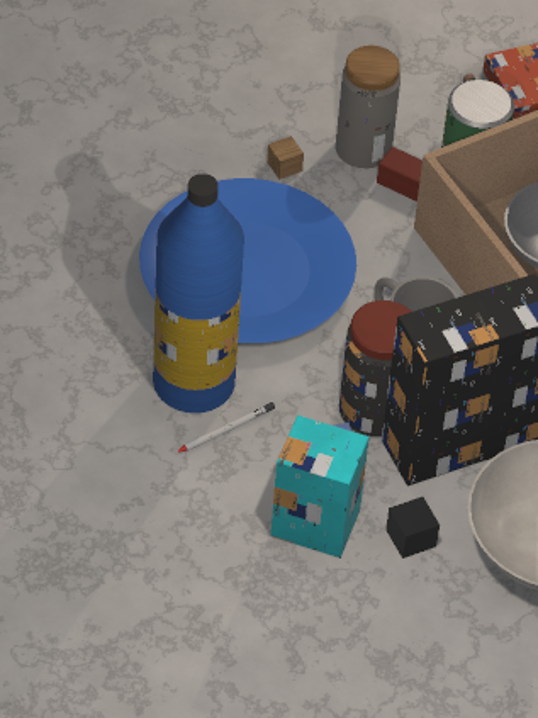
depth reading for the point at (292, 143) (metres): 3.25
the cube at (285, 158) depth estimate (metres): 3.24
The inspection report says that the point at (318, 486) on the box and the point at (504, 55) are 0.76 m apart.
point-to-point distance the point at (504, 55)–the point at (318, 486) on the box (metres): 0.76
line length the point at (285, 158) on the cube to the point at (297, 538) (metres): 0.53
